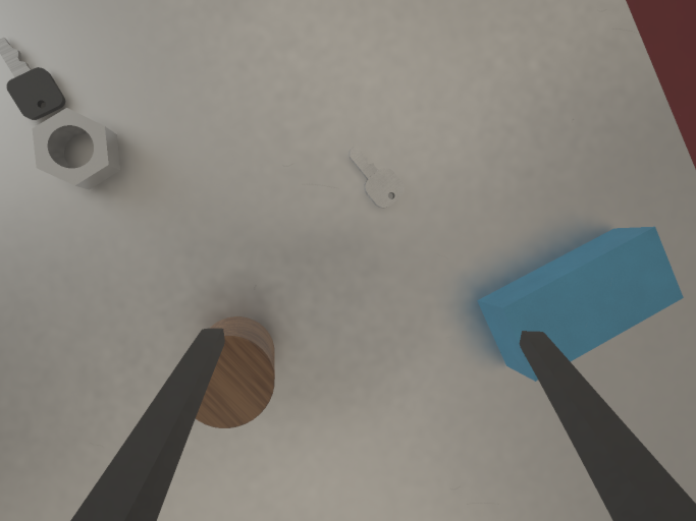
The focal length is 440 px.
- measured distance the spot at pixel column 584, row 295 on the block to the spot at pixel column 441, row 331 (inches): 3
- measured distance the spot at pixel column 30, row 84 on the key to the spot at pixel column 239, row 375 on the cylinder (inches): 7
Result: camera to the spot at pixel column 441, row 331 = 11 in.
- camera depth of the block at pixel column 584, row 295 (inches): 10
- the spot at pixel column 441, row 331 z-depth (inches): 11
